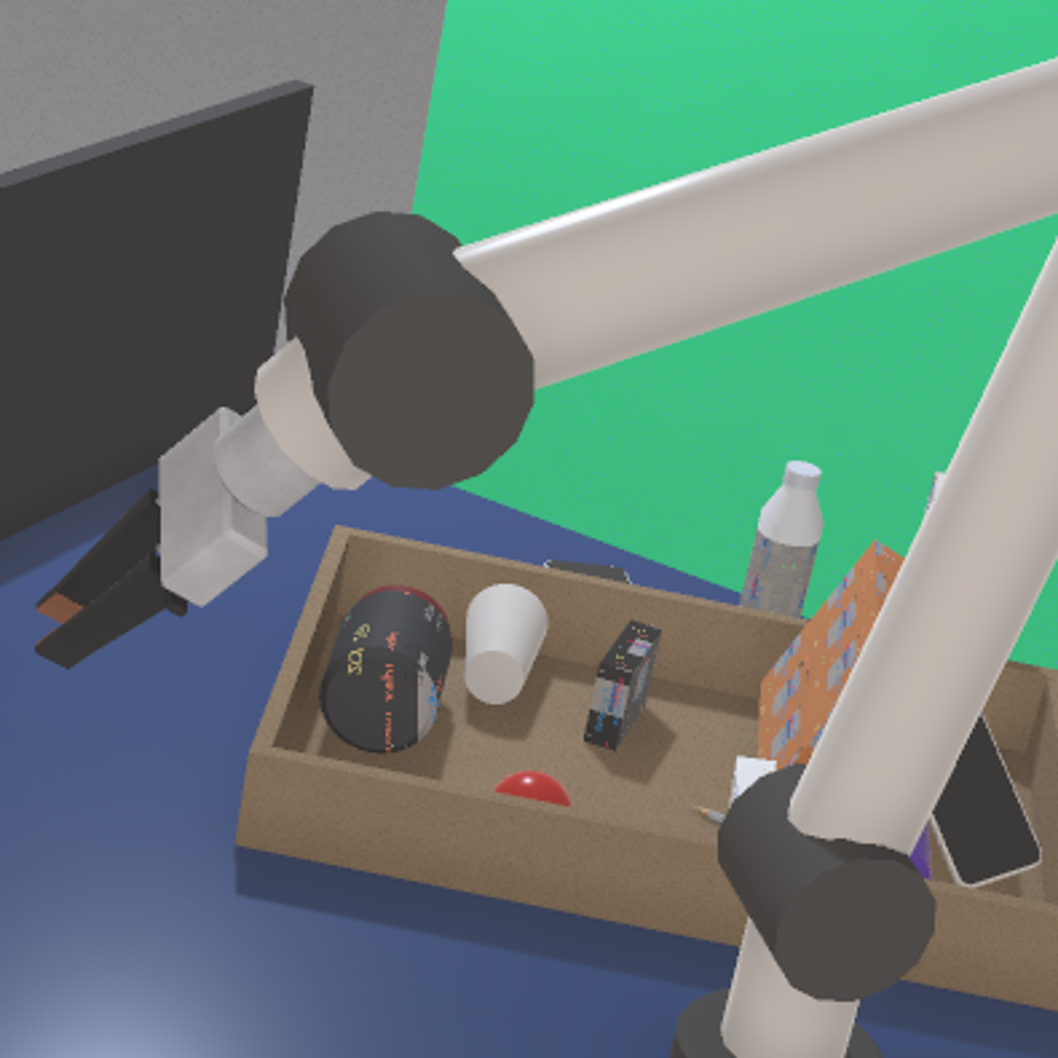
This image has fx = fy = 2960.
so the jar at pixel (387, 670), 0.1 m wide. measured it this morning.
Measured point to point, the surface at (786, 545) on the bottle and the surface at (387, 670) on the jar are 0.54 m apart.
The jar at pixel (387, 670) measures 0.1 m across.
